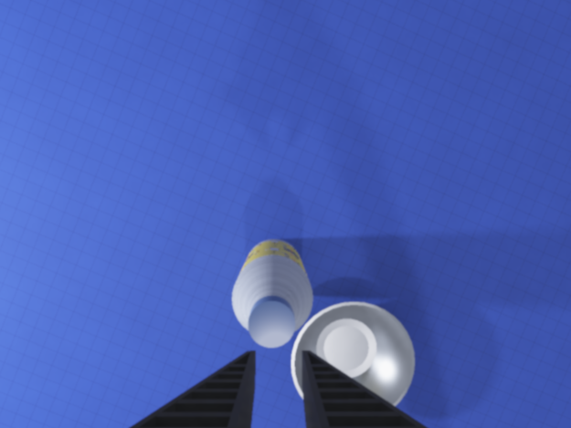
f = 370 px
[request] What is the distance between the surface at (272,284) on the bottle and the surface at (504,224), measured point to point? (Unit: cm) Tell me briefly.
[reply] About 31.4 centimeters.
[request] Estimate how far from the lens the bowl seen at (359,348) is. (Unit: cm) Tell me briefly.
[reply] Close to 42.8 centimeters.
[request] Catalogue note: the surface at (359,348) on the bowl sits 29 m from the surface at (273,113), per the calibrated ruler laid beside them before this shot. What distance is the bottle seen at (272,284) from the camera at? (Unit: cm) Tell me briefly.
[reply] 26.3 centimeters from the camera.
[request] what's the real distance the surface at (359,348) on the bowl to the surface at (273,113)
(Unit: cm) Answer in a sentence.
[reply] It looks closer to 28.7 centimeters, so I'd double-check that 29 m.
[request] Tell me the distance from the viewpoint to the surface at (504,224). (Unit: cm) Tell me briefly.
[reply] 42.9 centimeters from the camera.
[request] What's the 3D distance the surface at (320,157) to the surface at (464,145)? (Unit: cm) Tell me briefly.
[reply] 16.7 centimeters
